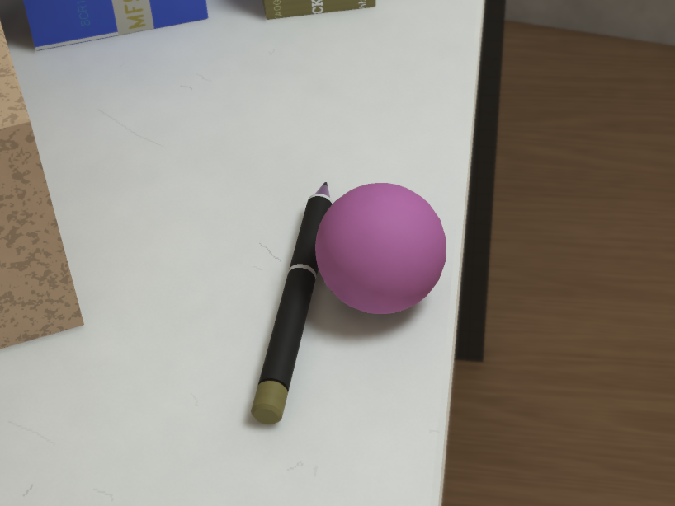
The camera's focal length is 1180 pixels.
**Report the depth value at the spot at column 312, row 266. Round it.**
0.37 m

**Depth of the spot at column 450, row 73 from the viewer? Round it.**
0.46 m

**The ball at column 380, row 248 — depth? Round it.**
0.34 m

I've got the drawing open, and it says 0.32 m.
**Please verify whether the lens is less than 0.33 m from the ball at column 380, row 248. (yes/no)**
Yes

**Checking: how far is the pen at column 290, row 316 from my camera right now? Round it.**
0.34 m

